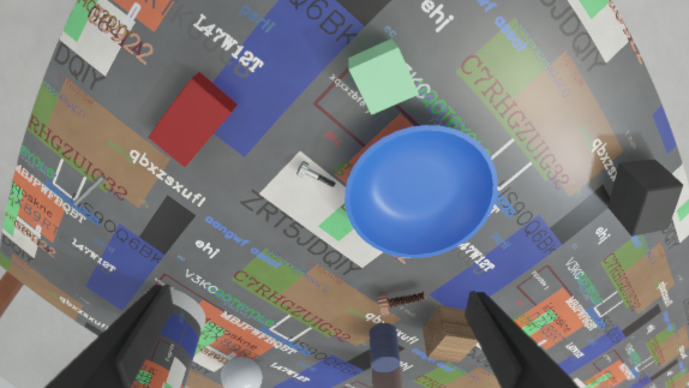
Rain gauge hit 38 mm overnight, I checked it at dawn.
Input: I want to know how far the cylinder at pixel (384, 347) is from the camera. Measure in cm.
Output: 29.4cm
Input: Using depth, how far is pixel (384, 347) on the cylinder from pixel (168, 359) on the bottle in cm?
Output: 16.8cm
